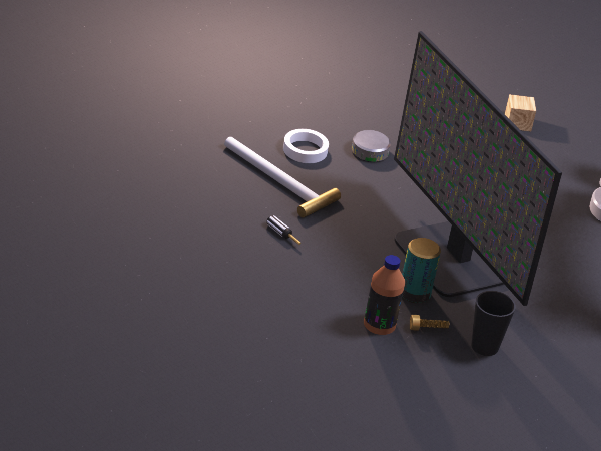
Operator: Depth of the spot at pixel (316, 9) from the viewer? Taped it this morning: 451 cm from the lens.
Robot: Based on your figure, 451 cm.
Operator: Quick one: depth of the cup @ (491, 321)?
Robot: The camera is 344 cm from the cup @ (491, 321).
